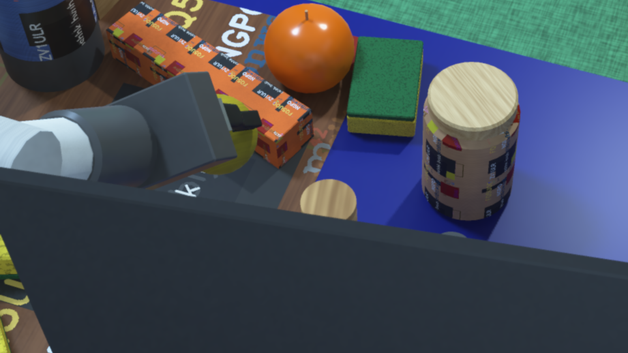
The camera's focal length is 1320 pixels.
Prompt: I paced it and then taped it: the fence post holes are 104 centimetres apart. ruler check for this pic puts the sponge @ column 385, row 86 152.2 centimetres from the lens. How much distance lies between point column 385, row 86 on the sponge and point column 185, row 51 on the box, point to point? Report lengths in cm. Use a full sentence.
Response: Taking depth into account, point column 385, row 86 on the sponge and point column 185, row 51 on the box are 23.8 centimetres apart.

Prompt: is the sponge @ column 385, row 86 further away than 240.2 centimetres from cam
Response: no

